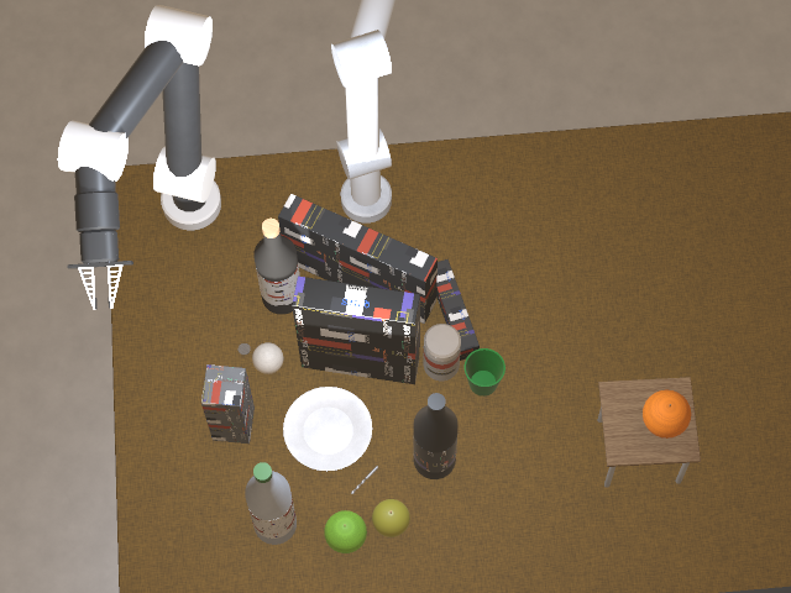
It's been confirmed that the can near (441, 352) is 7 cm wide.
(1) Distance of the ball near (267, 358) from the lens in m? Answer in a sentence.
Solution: The distance from the camera to the ball near (267, 358) is 3.82 m.
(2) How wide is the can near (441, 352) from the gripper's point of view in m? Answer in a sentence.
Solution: The can near (441, 352) measures 0.07 m across.
